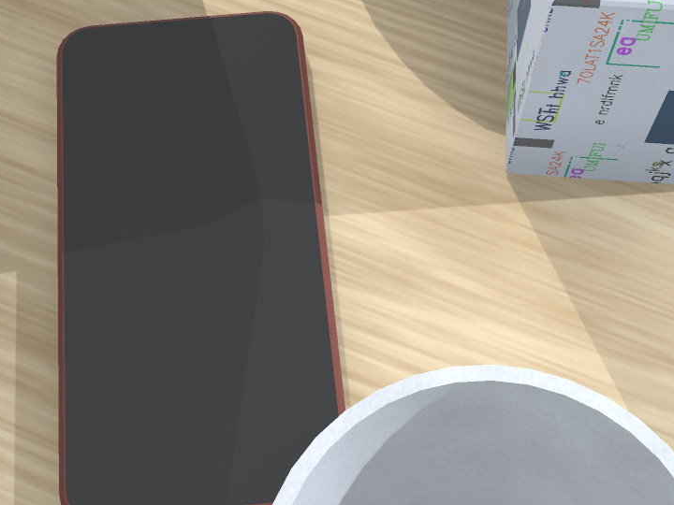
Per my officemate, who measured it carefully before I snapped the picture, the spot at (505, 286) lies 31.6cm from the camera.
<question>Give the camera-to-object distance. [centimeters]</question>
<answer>It's 31.6 centimetres.</answer>
